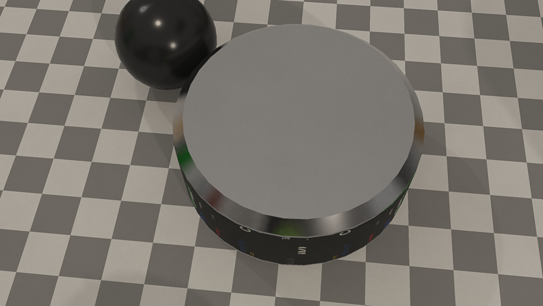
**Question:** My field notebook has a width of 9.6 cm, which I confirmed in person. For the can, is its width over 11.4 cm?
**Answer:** No.

